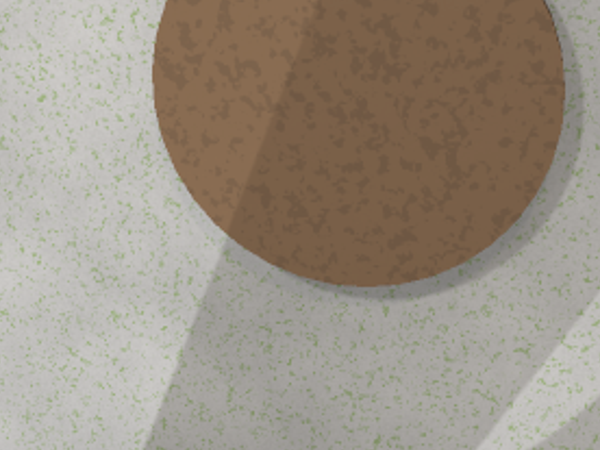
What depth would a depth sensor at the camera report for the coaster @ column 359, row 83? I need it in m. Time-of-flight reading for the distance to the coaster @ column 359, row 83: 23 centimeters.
0.23
